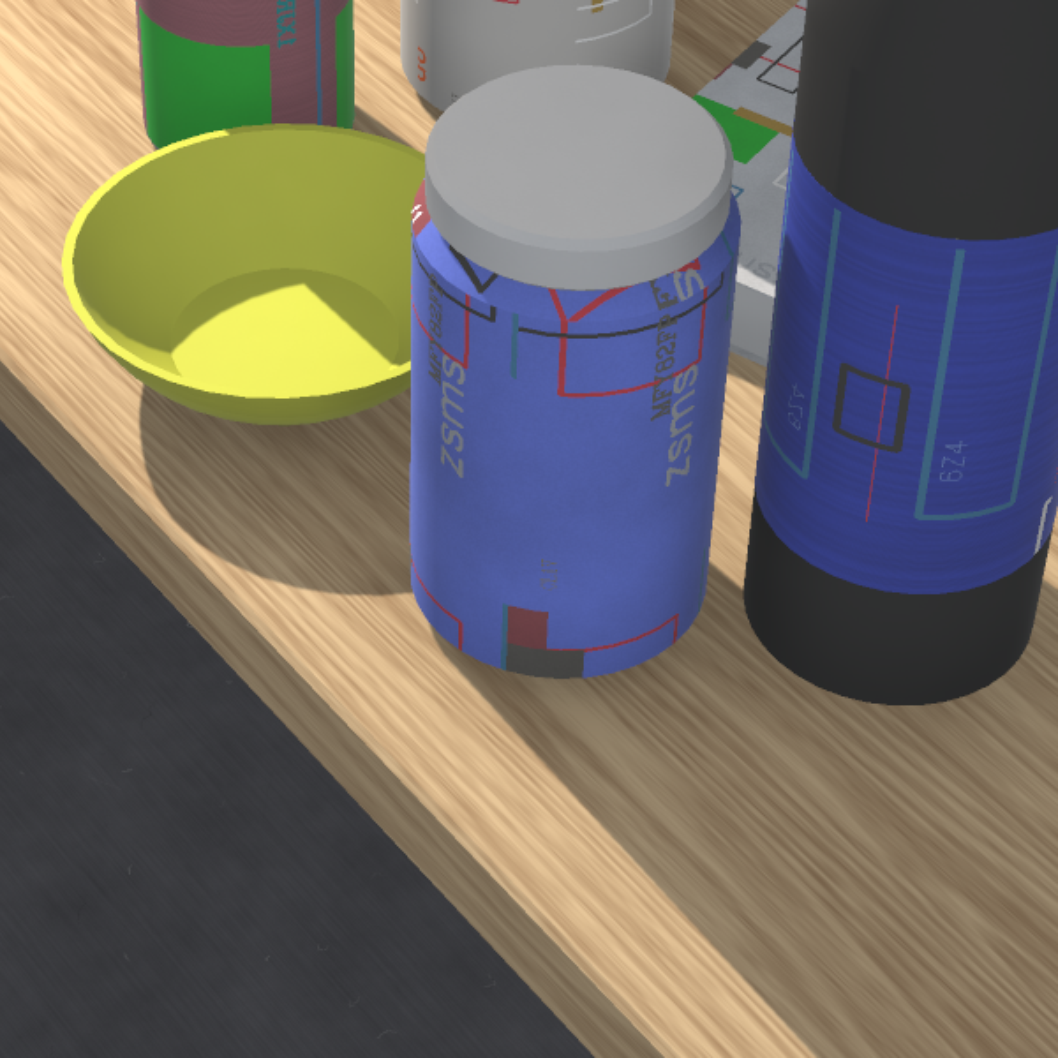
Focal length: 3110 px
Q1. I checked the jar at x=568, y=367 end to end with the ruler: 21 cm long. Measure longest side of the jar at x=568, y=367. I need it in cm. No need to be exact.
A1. 21 cm

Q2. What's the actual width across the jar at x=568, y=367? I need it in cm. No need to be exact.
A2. about 10 cm

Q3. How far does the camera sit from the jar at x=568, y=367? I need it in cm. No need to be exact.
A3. about 98 cm

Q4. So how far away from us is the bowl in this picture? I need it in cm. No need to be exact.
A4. about 124 cm

